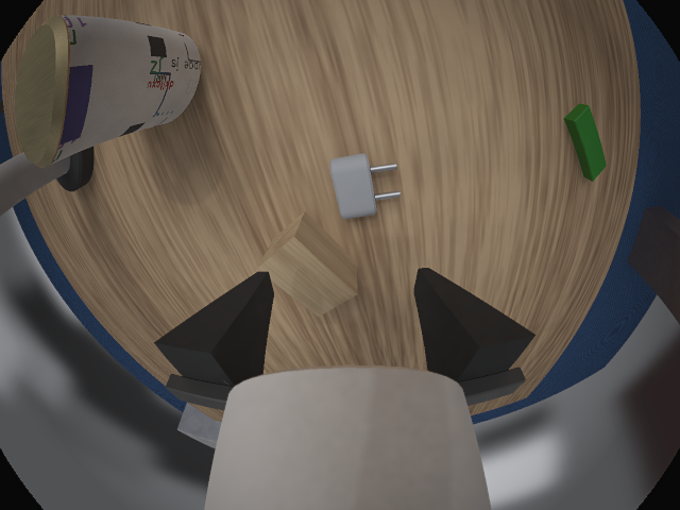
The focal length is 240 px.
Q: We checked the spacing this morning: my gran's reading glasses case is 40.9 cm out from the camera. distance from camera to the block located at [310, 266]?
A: 15.4 cm
